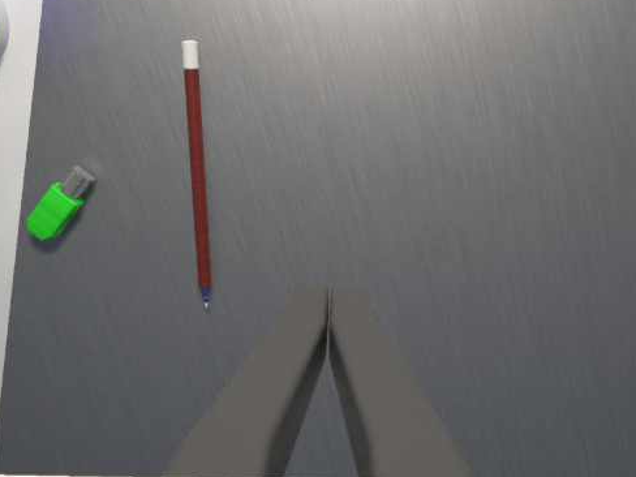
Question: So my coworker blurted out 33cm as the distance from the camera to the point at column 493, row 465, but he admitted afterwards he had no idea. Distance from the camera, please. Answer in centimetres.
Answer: Roughly 40.7cm.

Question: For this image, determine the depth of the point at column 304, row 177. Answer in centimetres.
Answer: 36.3cm.

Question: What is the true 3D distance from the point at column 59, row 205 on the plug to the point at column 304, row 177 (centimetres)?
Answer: I get 13.5cm.

